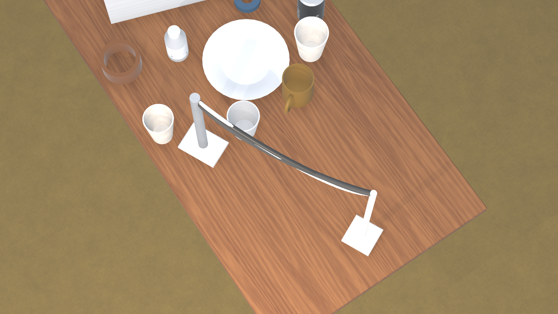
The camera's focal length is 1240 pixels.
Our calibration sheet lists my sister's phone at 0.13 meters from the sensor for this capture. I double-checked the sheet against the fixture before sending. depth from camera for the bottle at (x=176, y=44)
2.89 meters
